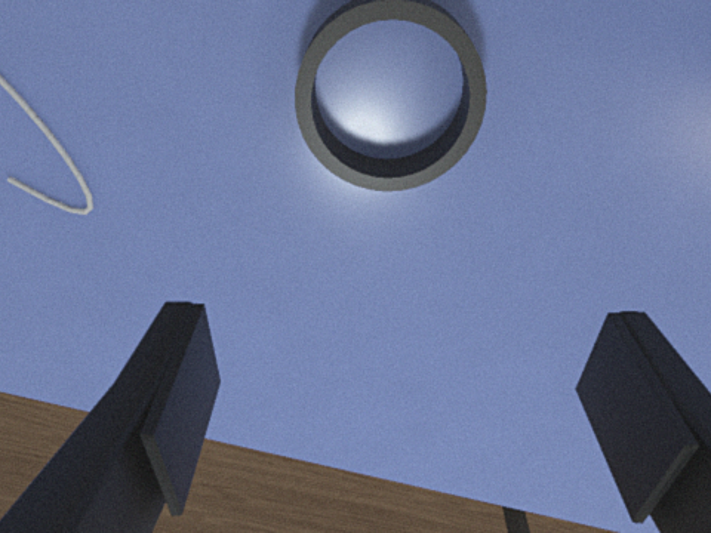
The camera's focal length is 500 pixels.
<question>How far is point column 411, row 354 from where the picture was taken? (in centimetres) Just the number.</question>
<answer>37.6</answer>
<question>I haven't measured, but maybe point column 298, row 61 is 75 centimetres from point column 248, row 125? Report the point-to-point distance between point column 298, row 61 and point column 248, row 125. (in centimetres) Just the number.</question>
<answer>4.5</answer>
